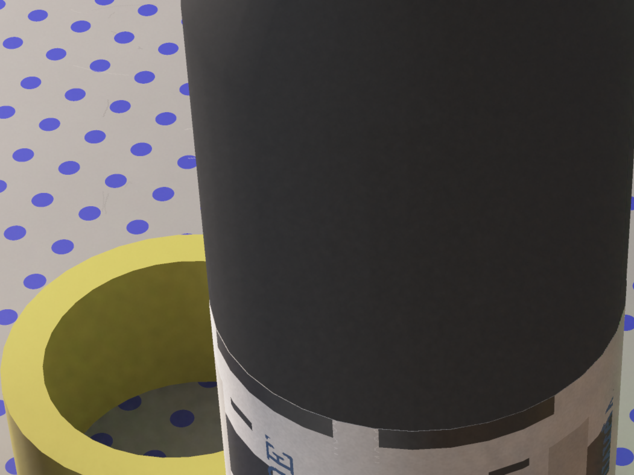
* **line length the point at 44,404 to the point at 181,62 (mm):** 218
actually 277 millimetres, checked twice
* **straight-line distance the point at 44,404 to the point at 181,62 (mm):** 277
